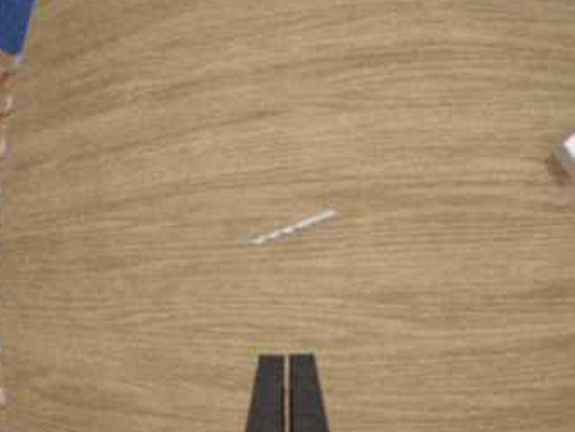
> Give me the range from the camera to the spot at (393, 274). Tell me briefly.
In camera coordinates, the spot at (393, 274) has a depth of 282 mm.
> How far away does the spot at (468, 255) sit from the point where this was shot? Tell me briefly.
The spot at (468, 255) has a depth from the camera of 270 mm.
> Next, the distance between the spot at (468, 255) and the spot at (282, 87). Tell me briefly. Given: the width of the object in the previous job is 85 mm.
Measured point to point, the spot at (468, 255) and the spot at (282, 87) are 192 mm apart.
